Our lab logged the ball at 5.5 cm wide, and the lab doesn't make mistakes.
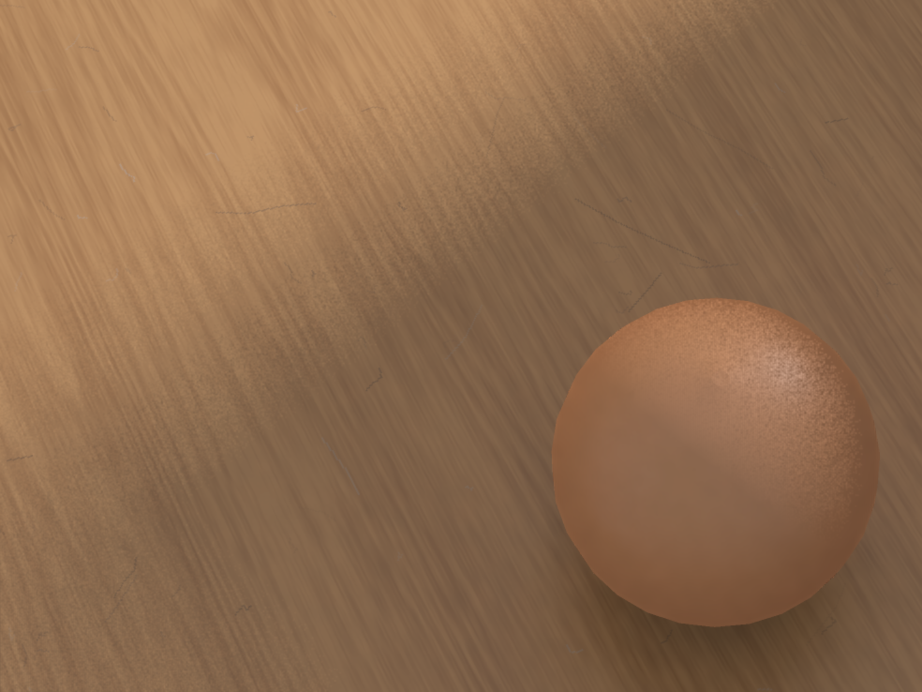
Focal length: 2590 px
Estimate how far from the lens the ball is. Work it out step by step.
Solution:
Actual span = 5.5 cm (given)
Edges: (553, 444), (877, 480)
Span in the image = sqrt((877 - 553)^2 + (480 - 444)^2) = 326 px
Distance = focal length * actual span / span in the image = 2590 * 5.5 / 326 = 43.7 cm
